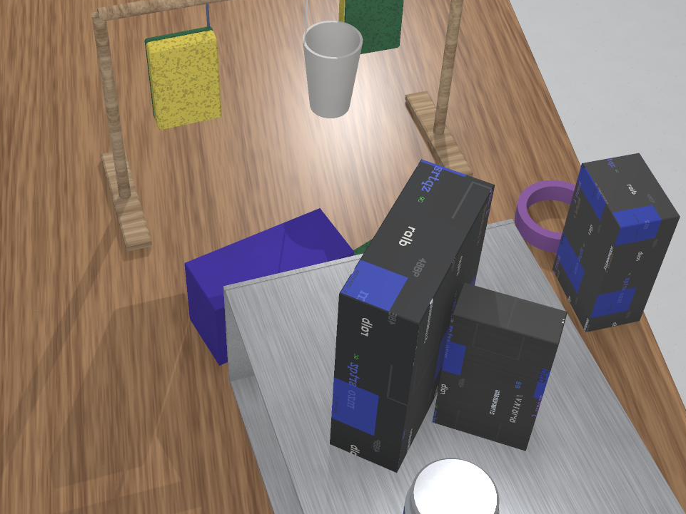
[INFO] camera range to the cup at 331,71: 125.6 cm
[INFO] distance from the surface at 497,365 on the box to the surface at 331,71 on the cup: 46.6 cm
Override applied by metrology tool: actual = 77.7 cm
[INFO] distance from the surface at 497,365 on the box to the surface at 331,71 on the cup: 77.7 cm
